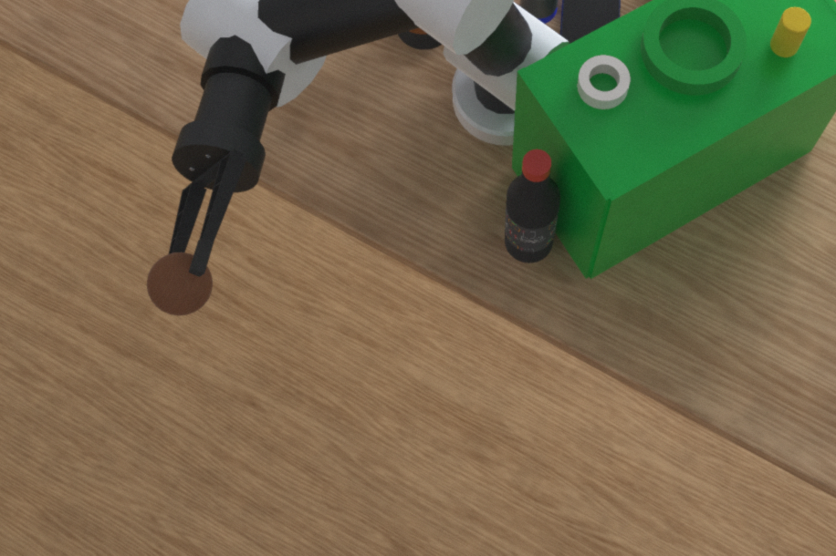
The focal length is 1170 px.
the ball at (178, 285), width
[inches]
2.2
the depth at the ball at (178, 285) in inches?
40.1
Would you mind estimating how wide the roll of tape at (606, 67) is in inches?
2.1
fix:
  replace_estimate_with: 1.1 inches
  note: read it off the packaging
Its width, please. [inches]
1.1
